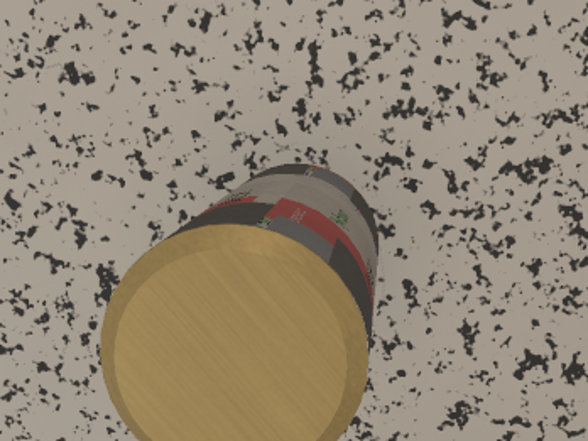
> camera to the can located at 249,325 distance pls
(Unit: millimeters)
173 mm
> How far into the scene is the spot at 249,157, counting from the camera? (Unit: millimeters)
304 mm
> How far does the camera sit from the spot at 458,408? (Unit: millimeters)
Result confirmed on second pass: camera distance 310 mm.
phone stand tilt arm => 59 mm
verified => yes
310 mm
